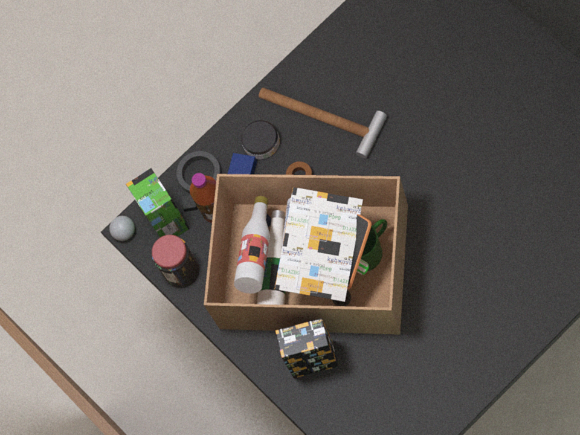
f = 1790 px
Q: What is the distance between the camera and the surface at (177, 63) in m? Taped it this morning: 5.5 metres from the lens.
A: 5.5
